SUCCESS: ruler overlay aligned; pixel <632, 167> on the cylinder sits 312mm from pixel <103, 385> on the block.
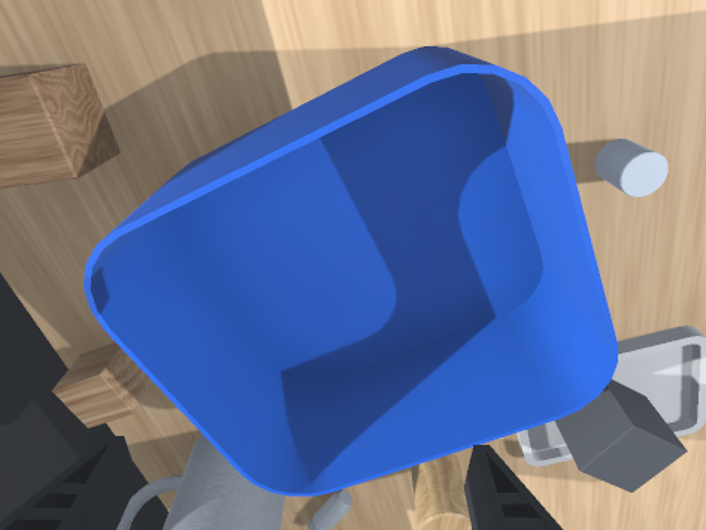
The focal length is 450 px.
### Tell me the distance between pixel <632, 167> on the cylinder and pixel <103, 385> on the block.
It comes to 312mm.

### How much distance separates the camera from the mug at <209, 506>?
That's 282mm.

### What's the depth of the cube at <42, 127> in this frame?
The camera is 191mm from the cube at <42, 127>.

